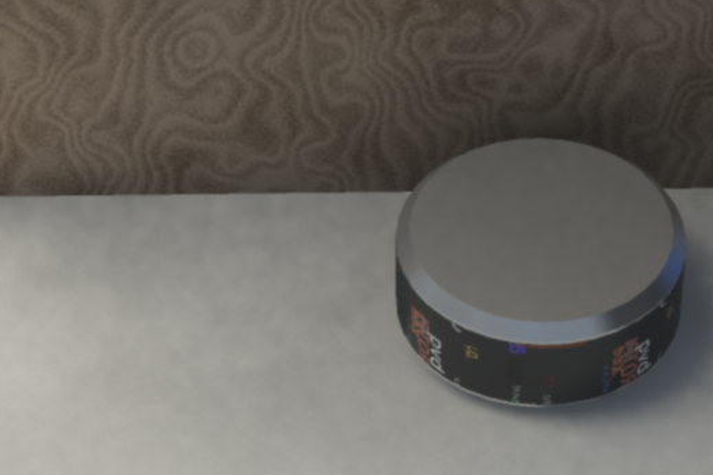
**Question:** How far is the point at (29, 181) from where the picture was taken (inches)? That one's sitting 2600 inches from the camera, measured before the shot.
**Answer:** I think there's been a mix-up: it looks like 35 inches, not 2600 inches.

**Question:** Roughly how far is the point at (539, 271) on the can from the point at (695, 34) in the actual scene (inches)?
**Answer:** 4 inches

